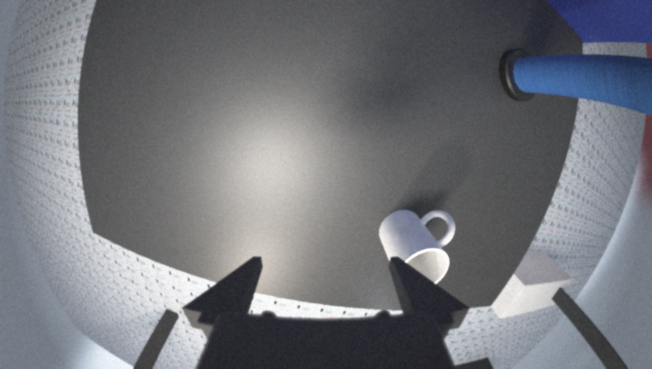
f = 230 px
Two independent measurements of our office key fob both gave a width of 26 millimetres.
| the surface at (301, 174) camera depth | 322 millimetres. |
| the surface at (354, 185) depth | 330 millimetres. |
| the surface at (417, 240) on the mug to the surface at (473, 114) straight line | 209 millimetres. |
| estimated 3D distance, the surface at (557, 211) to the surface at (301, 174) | 2187 millimetres. |
